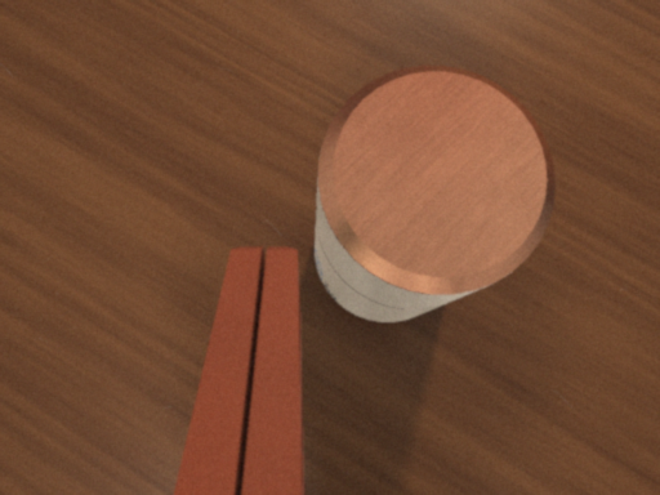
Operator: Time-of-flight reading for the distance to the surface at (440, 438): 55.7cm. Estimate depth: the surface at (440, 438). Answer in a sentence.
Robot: The range from the camera to the surface at (440, 438) is 55.7cm.
